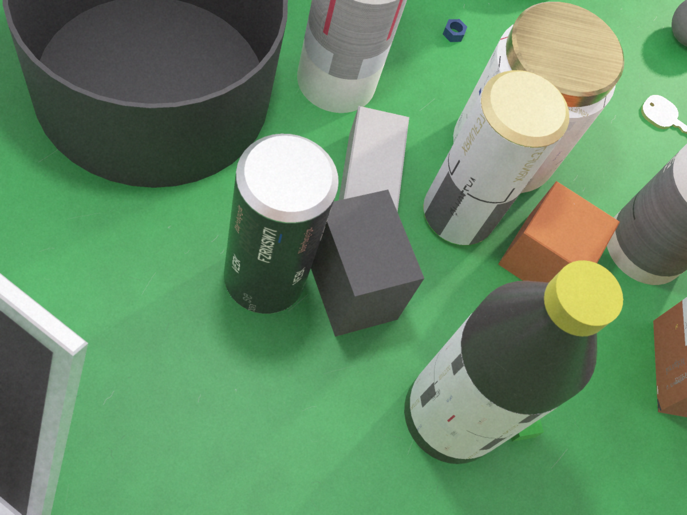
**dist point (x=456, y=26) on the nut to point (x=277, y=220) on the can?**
32.2 cm

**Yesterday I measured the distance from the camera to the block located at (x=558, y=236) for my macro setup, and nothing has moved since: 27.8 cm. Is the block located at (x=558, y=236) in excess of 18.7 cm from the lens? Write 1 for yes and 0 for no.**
1

